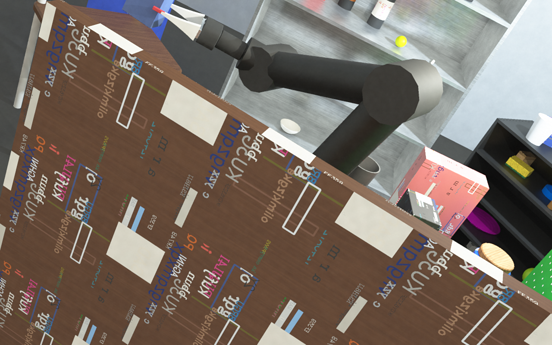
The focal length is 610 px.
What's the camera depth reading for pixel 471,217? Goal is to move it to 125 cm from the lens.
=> 260.5 cm
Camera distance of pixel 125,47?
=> 56.4 cm
